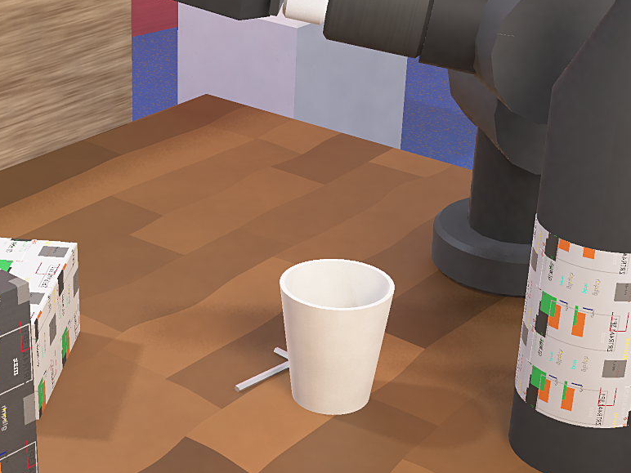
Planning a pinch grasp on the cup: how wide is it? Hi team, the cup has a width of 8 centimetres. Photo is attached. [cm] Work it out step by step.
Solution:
Physical size = 8.0 cm, as given
So the width is 8.0 cm.
